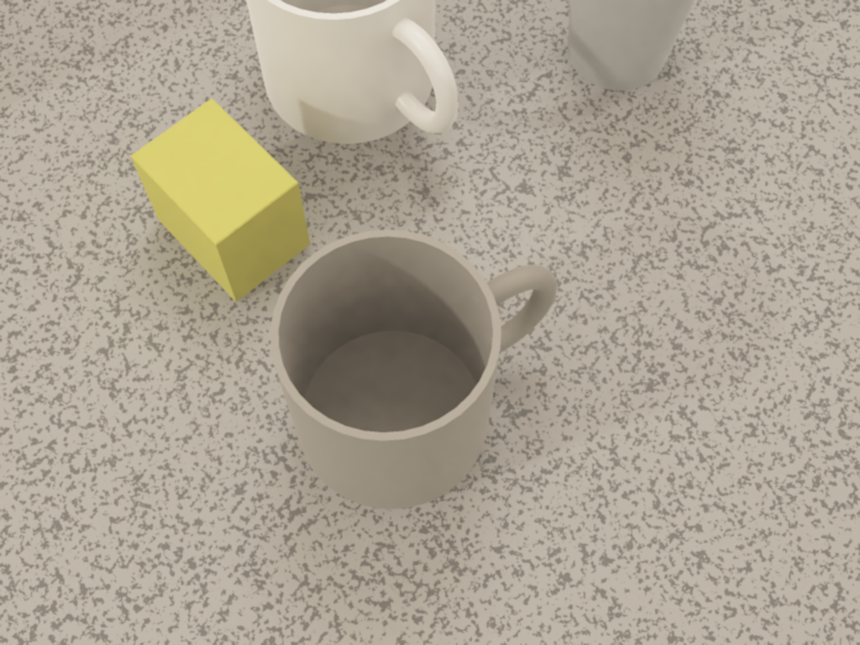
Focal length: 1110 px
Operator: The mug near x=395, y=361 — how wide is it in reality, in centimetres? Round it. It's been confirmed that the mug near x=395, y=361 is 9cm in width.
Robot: 9cm
